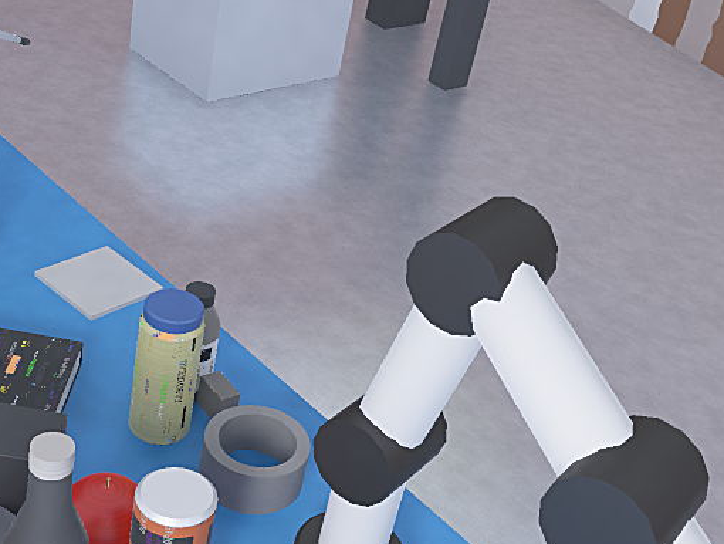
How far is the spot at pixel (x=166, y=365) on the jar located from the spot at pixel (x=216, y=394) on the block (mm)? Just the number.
100
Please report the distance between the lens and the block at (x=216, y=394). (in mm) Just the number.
1167
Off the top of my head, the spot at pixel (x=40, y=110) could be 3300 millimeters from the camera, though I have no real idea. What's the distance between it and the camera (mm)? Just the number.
3243
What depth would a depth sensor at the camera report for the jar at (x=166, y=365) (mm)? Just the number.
1081
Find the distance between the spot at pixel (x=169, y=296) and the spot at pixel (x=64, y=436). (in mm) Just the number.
310
